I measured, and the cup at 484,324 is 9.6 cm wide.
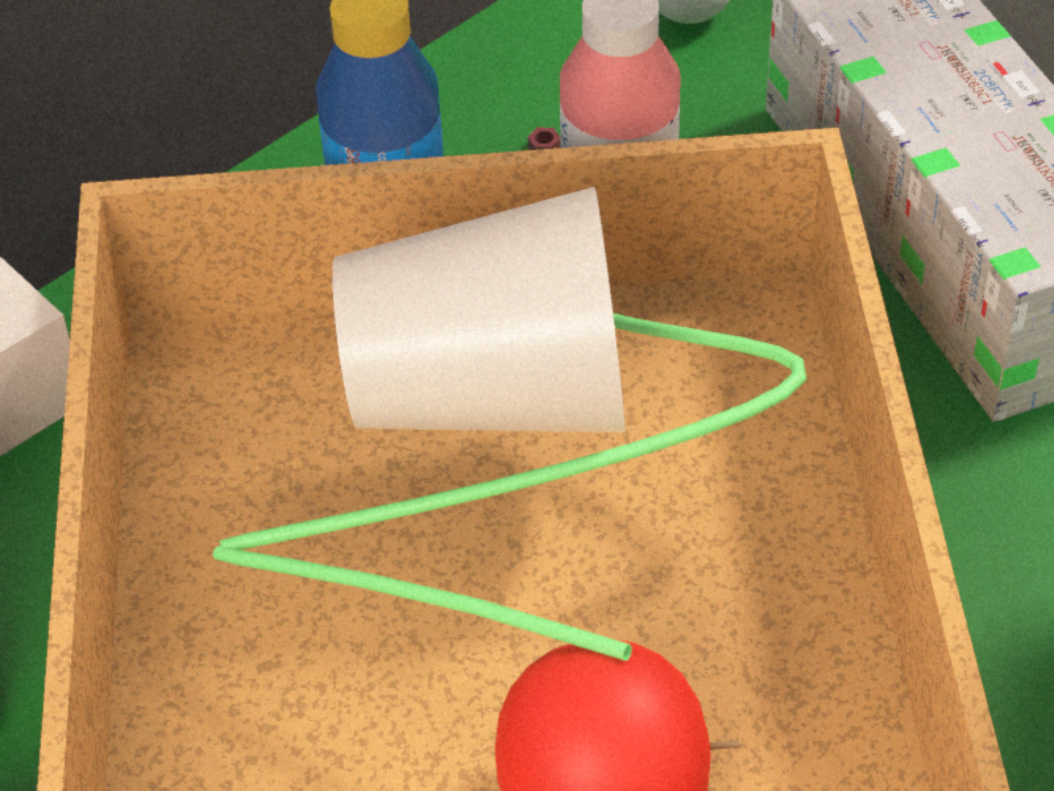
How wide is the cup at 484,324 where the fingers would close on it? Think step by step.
Real size = 9.6 cm, as given
So the width is 9.6 cm.
